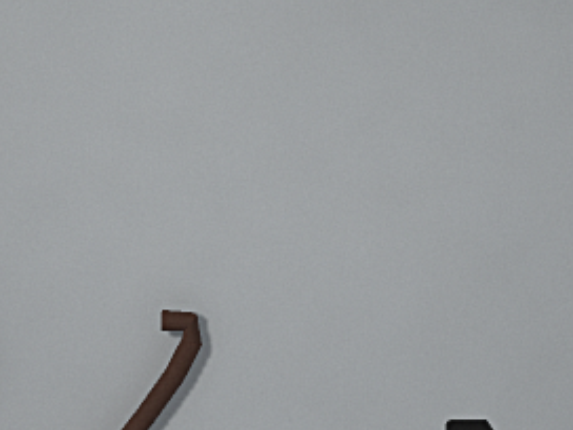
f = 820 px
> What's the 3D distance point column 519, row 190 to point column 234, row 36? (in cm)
9.1 cm
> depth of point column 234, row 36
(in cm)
22.1 cm
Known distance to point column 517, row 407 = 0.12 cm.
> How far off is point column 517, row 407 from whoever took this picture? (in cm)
That 0.12 cm doesn't fit this picture. I'd estimate 24.6 cm.
